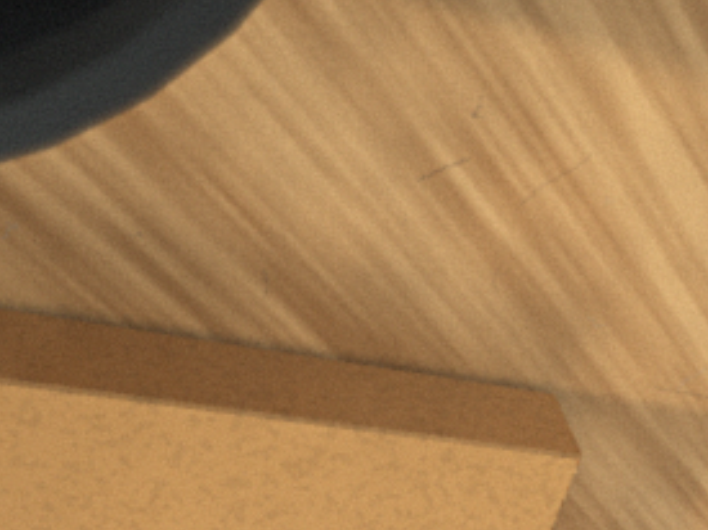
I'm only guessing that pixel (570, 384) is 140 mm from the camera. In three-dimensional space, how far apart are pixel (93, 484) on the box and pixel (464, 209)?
roughly 88 mm
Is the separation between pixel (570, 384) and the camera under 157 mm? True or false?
false
